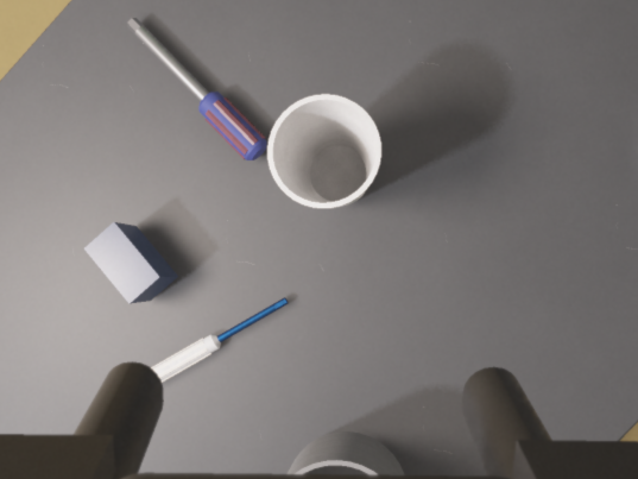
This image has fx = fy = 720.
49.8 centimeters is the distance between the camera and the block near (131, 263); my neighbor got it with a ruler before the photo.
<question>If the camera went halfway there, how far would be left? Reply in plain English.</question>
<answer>It works out to 24.9 centimeters.</answer>
